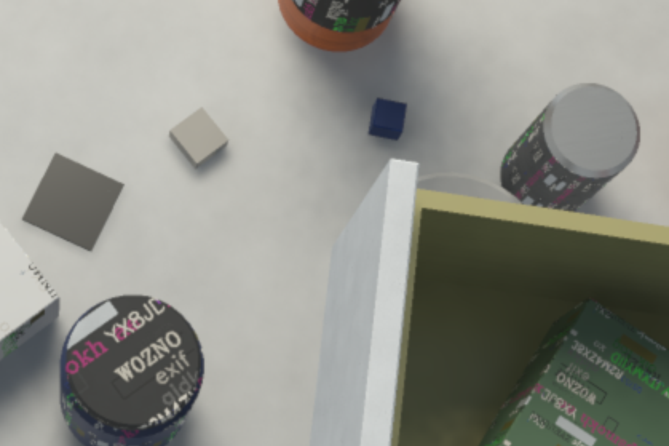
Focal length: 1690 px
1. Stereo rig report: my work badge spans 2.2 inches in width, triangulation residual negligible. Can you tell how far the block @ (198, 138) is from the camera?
About 47 inches from the camera.
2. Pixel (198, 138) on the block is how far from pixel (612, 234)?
About 20.1 inches, straight-line.
